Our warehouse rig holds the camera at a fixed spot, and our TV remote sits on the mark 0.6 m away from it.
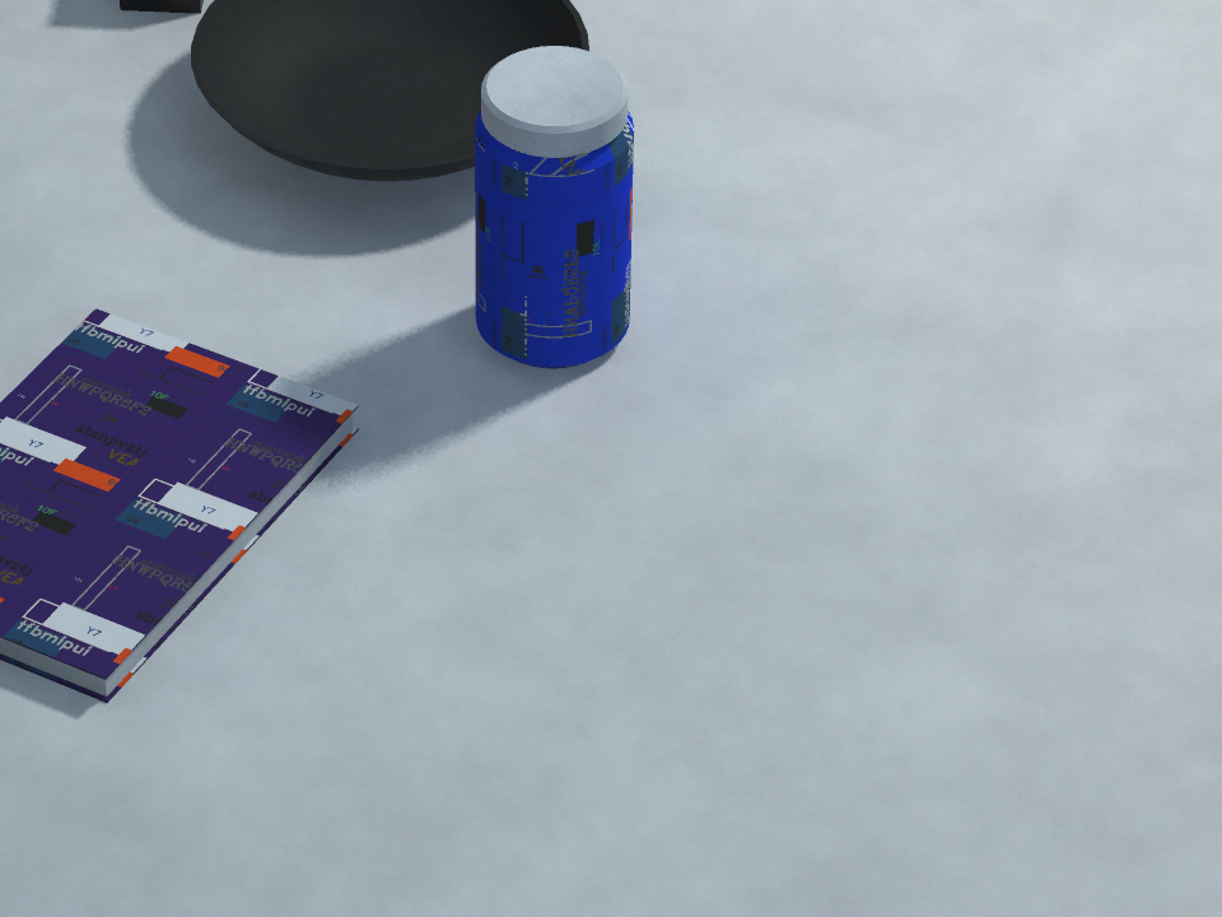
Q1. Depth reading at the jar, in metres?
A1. 1.85 m

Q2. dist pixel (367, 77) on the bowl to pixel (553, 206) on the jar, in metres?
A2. 0.23 m

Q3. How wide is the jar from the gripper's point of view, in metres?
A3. 0.06 m

